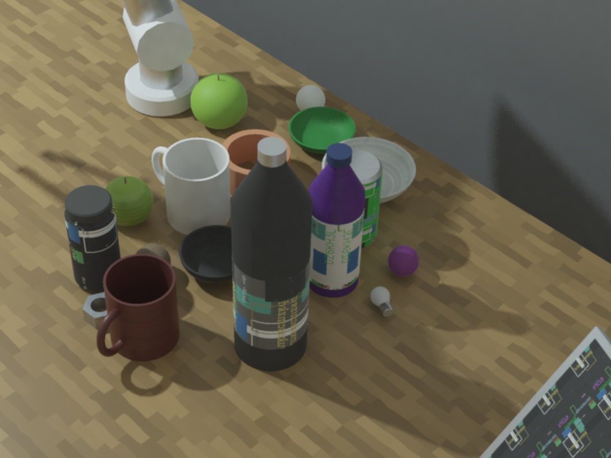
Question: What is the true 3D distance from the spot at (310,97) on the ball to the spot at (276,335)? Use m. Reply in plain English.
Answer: Just about 0.48 metres.

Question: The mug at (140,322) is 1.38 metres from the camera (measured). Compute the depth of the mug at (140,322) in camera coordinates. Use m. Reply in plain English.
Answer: Depth: 1.38 metres.

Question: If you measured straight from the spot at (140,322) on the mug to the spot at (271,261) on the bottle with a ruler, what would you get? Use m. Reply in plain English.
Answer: I get 0.19 metres.

